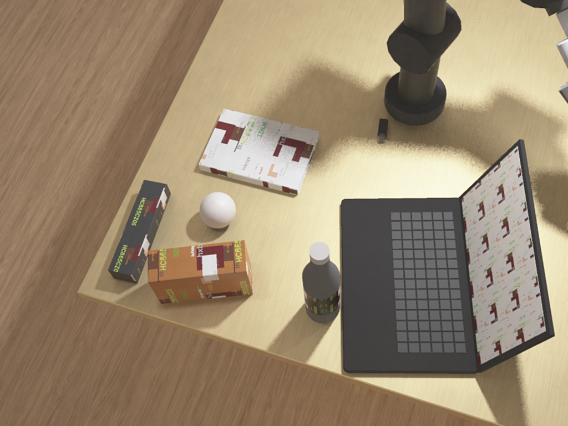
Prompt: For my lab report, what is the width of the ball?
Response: around 0.06m

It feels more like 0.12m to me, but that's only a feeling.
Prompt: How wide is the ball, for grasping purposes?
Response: around 0.06m

